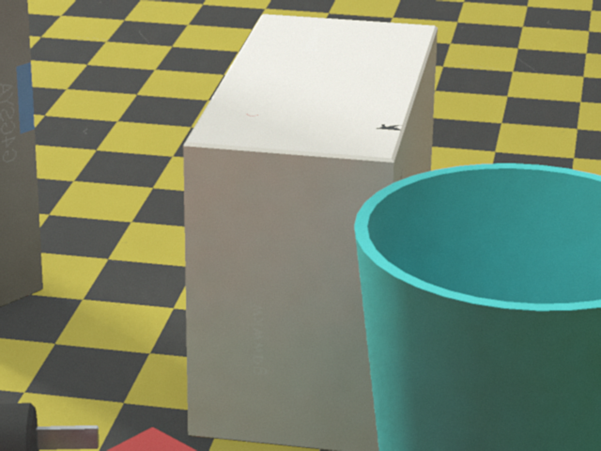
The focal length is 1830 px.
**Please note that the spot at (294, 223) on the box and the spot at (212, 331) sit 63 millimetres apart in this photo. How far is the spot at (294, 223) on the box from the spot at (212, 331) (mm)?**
63 millimetres.

